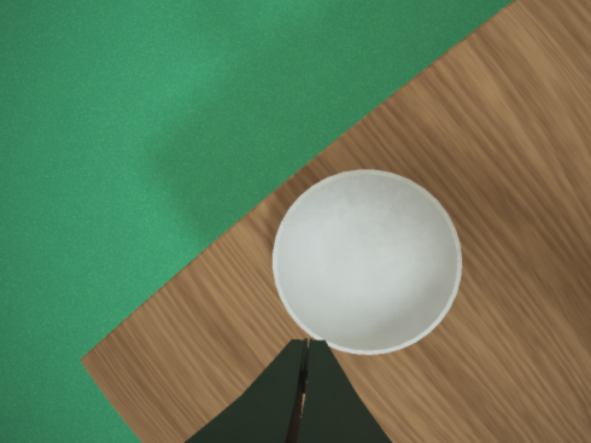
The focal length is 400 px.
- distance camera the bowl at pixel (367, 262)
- 27.8 centimeters
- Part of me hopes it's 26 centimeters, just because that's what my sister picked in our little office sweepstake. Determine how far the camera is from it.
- 27.8 centimeters
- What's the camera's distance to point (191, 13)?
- 93.7 centimeters
